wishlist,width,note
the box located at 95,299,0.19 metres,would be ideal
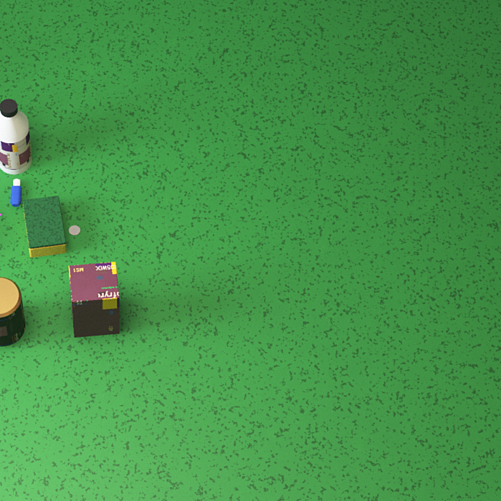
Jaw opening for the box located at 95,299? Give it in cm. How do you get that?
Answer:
Distance ≈ 202.0 cm
Opposite edges: (71, 301), (119, 297)
Apparent span = √((119 - 71)² + (301 - 297)²) = 48 px
Focal length ≈ 1290 px
Real span = distance × apparent span / focal length = 202.0 × 48 / 1290 = 7.5 cm
